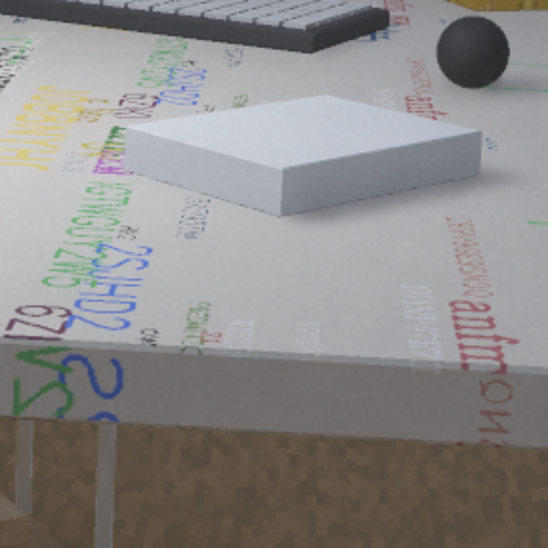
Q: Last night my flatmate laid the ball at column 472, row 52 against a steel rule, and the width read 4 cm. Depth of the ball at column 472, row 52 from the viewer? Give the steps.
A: True size ~ 4.0 cm (from the question)
Edge pixels: (448, 77), (498, 27)
Apparent size = sqrt((498 - 448)**2 + (77 - 27)**2) = 71 px
Focal length ~ 1990 px
Distance from the camera = focal length * true size / apparent size = 1990 * 4.0 / 71 = 112.1 cm
